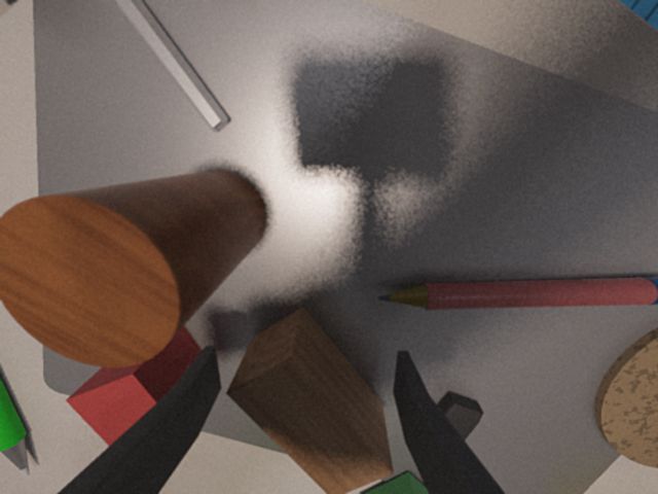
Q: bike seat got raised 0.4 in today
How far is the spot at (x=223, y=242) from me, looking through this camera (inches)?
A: 3.1 in
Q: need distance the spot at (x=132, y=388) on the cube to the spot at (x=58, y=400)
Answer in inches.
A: 4.1 in
